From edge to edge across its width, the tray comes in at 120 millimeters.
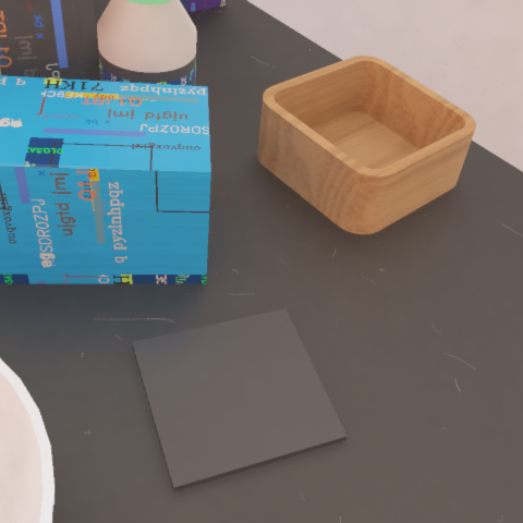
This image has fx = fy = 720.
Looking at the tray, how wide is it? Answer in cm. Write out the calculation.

True size = 12.0 cm (your figure)
No estimate is needed, so the answer is 12.0 cm.
